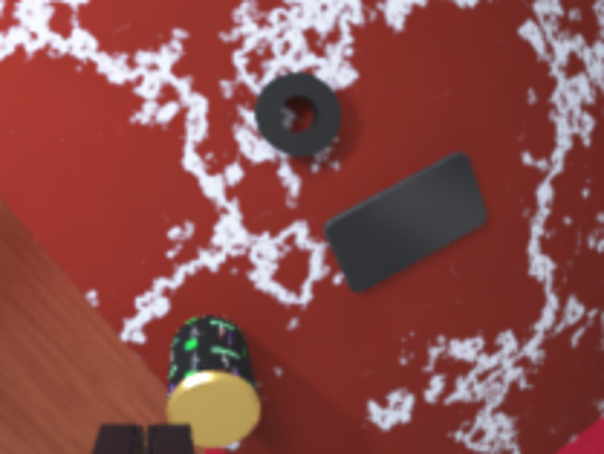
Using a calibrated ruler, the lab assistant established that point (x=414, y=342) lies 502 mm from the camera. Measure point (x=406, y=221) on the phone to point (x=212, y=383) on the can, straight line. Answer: 232 mm
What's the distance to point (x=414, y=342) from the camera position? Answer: 502 mm
